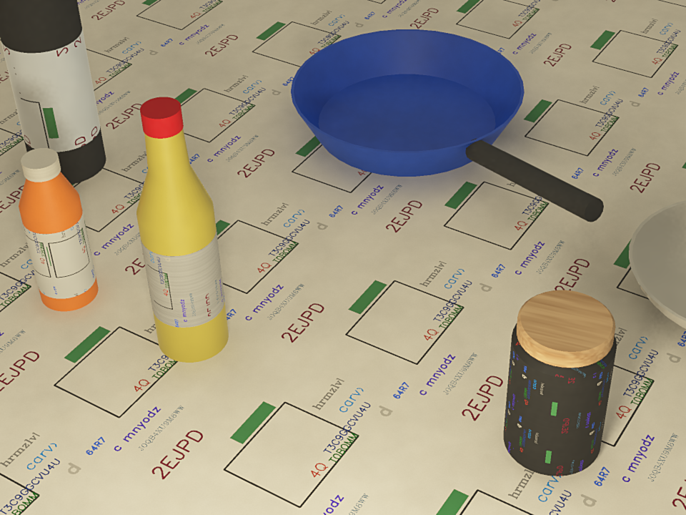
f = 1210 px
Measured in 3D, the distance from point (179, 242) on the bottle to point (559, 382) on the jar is 12 inches.
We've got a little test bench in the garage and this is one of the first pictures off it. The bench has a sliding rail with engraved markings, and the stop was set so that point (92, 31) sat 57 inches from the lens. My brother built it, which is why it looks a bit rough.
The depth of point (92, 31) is 57 inches.
